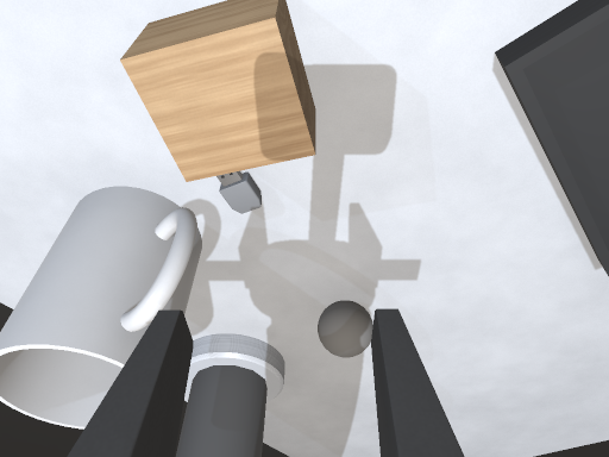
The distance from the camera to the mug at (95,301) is 0.211 meters.
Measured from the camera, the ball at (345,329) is 0.308 meters away.
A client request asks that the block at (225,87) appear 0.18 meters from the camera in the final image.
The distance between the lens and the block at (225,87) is 0.183 meters.
